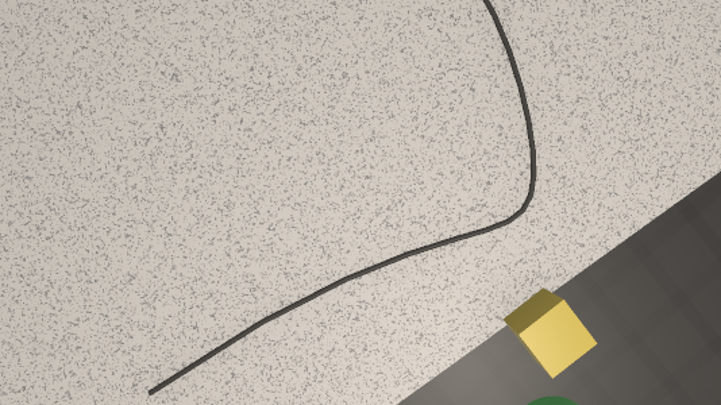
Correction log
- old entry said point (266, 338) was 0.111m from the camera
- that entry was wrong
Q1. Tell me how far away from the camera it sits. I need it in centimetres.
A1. 30.2 cm.

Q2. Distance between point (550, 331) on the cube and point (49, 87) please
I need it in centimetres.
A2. 31.9 cm.

